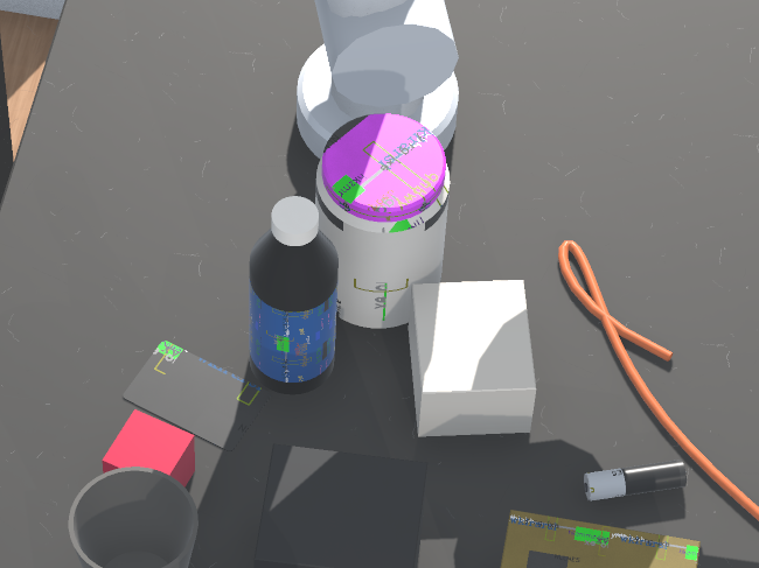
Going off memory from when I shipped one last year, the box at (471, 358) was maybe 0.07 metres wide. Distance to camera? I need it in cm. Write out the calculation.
Real size ≈ 7.9 cm
Opposite edges: (411, 360), (531, 355)
Size in pixels = √((531 − 411)² + (360 − 355)²) = 120 px
Focal length ≈ 3040 px
Depth = focal length × real size ÷ size in pixels = 3040 × 7.9 ÷ 120 = 200.1 cm
